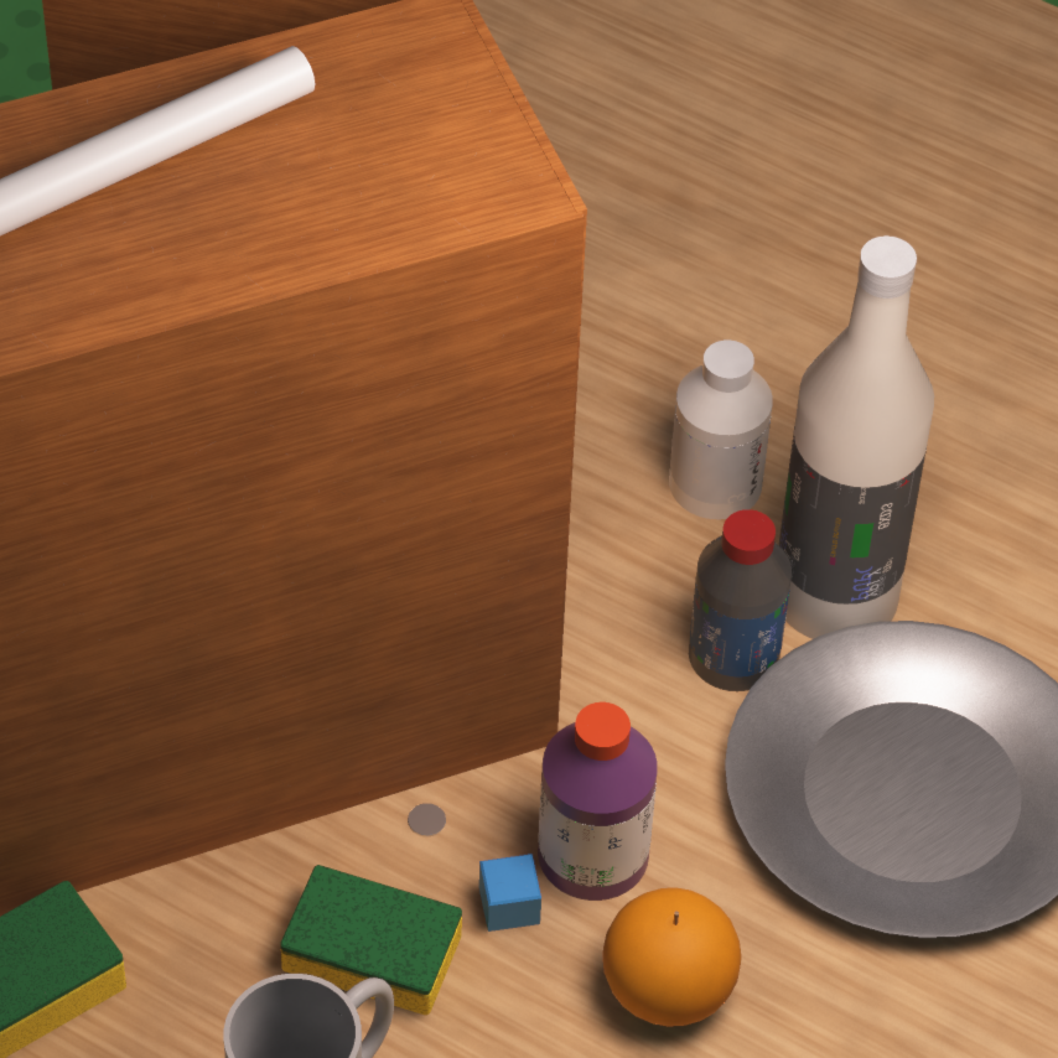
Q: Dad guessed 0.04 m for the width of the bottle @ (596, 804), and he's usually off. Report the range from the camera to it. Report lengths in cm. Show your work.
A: True span: about 6.3 cm
Endpoints: (540, 798), (654, 804)
Span in the image = sqrt((654 - 540)^2 + (804 - 798)^2) = 114 px
Focal length: about 3530 px
Depth = focal length * true span / span in the image = 3530 * 6.3 / 114 = 195.1 cm
